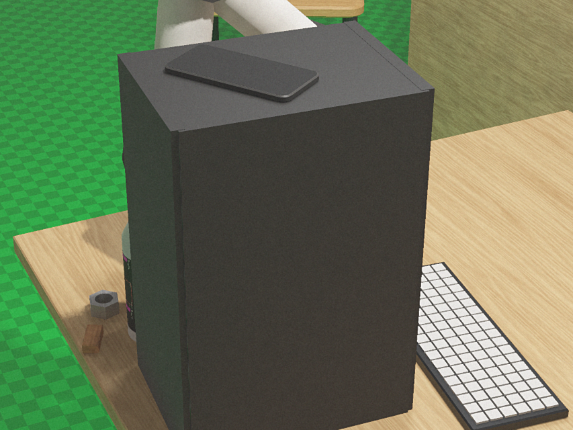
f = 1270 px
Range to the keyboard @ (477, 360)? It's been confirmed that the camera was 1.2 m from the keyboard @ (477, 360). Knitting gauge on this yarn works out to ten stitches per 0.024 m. I'll go with the given 1.2 m.
